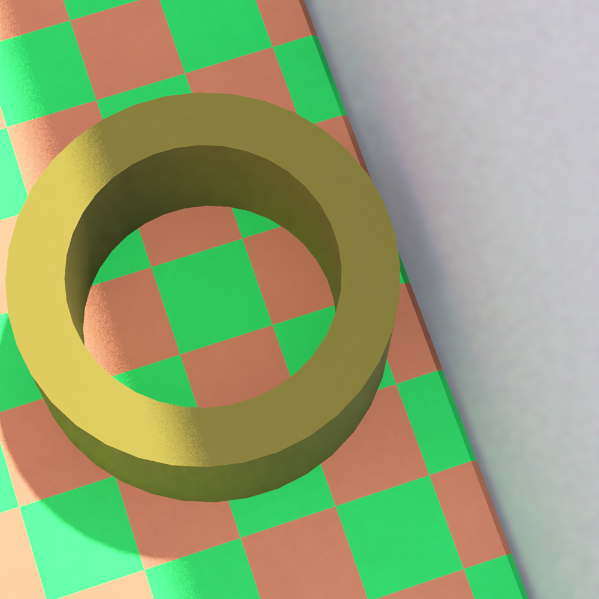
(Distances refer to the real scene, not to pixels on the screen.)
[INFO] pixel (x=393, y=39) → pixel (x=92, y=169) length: 95 mm
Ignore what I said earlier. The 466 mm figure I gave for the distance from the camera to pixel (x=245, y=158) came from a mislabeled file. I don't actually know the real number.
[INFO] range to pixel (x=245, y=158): 500 mm
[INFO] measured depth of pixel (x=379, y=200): 491 mm
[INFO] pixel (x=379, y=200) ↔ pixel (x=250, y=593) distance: 118 mm
